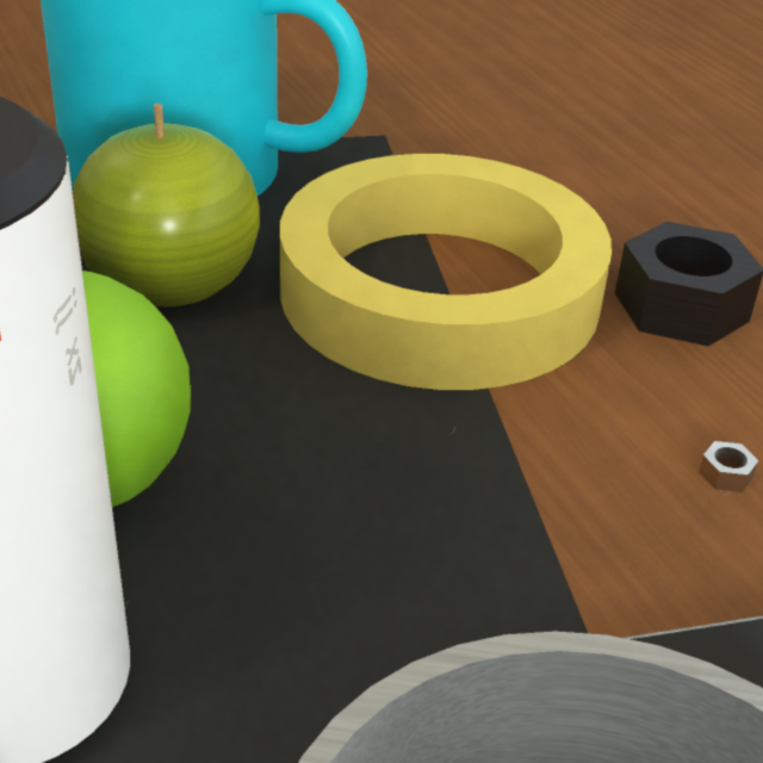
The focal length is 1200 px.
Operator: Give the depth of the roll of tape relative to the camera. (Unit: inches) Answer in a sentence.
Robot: The z-distance from the camera to the roll of tape is 13.6 inches.
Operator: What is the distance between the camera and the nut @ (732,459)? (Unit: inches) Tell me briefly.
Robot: The camera depth at the nut @ (732,459) is 13.2 inches.
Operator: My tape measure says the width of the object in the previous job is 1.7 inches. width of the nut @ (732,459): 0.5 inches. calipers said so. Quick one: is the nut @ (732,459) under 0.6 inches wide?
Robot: yes
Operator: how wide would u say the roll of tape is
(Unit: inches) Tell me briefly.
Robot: The roll of tape measures 3.7 inches across.
